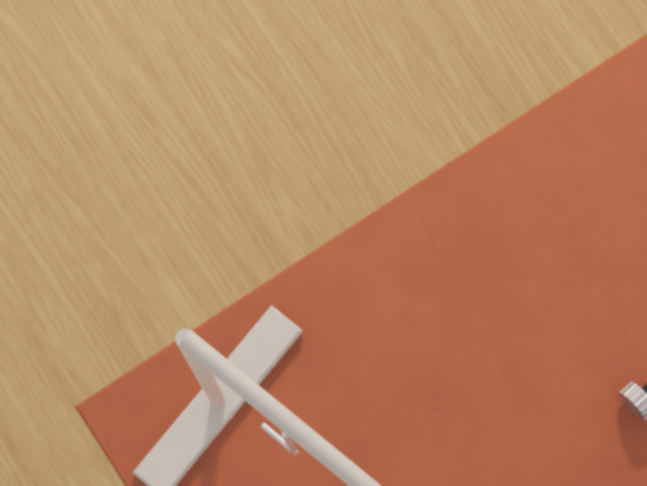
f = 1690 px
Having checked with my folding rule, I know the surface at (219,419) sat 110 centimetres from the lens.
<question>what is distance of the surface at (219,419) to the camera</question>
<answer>According to the information above, 110 centimetres.</answer>
